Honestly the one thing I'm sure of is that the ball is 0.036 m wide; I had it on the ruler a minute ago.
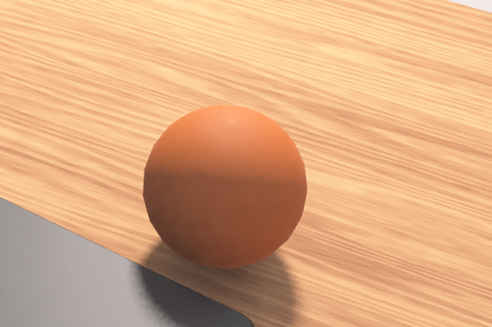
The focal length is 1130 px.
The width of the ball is 0.036 m.
